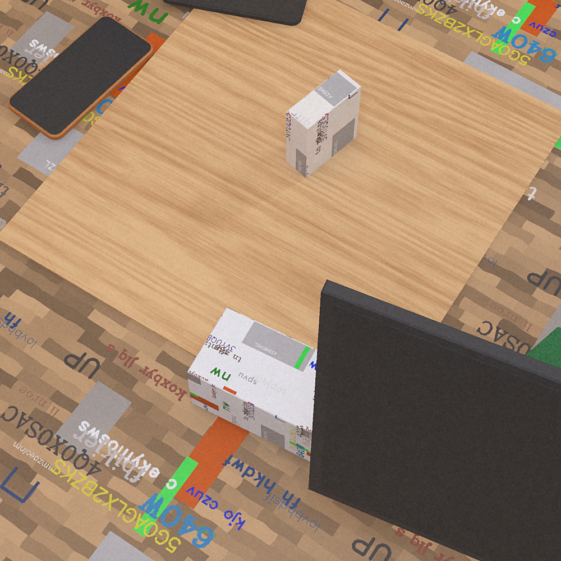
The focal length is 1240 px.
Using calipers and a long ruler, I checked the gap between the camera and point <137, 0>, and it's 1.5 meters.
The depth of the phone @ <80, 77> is 1.433 meters.
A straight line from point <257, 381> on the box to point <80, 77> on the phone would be 0.468 meters long.
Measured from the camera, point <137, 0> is 1.5 meters away.
